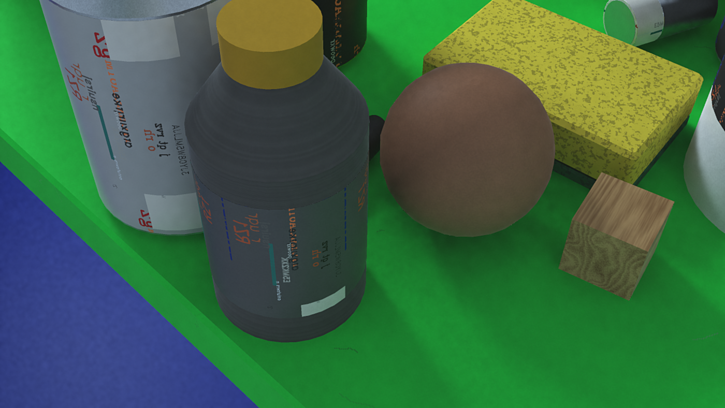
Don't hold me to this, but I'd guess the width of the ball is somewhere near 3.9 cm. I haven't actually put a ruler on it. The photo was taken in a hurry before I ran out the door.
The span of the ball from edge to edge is 6.4 cm.
